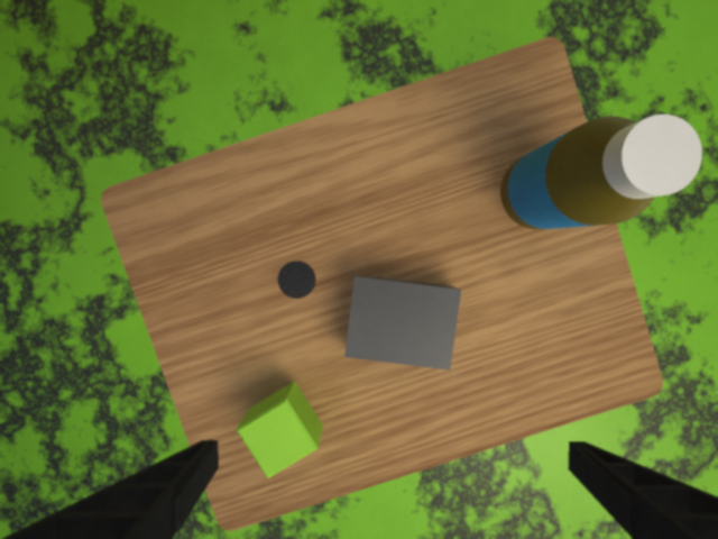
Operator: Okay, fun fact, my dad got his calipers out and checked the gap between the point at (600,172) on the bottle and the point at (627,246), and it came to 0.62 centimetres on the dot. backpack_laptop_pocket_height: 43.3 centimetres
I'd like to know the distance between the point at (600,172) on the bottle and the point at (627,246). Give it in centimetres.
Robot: About 12.6 centimetres, going by the photo. Is 0.62 centimetres a typo?
